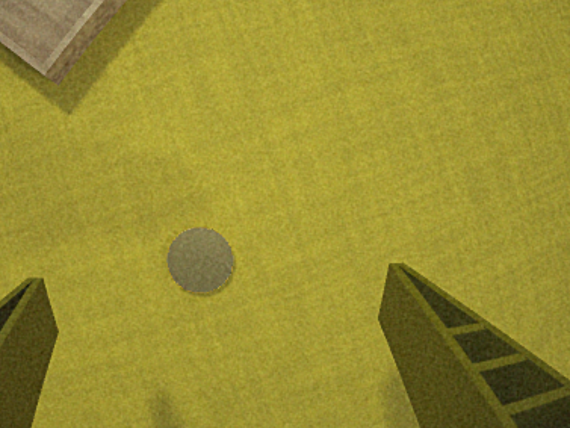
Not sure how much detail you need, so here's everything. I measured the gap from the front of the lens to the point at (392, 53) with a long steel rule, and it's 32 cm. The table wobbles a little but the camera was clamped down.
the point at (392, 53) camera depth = 32 cm
